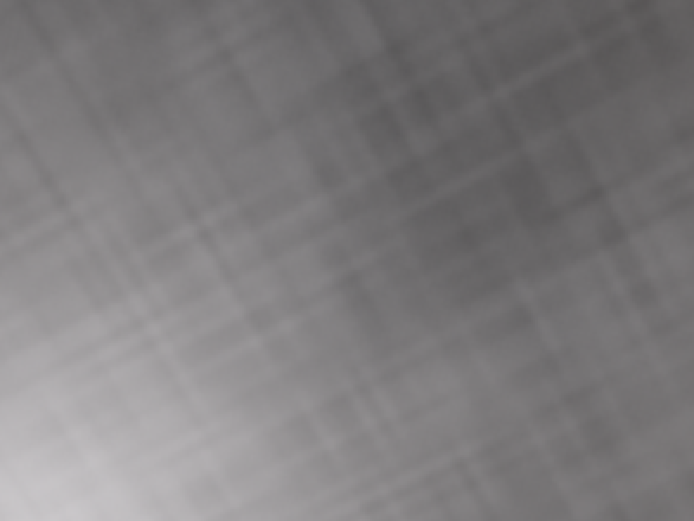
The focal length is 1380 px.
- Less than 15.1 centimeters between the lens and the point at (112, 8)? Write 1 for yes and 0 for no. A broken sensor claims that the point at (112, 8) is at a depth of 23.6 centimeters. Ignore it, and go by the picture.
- 0
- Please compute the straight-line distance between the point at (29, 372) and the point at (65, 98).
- ~4.3 centimeters
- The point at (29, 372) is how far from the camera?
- ~21 centimeters
